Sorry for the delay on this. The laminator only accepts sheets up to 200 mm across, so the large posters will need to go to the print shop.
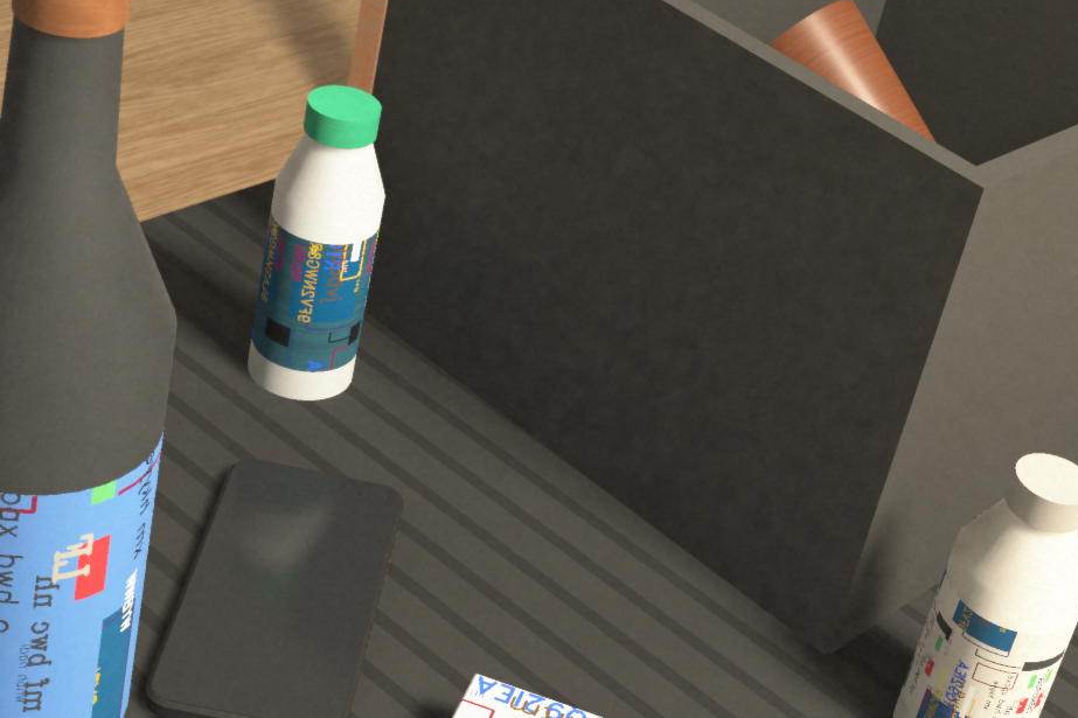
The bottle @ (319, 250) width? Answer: 44 mm
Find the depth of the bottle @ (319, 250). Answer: 891 mm
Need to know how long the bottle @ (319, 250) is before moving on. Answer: 139 mm
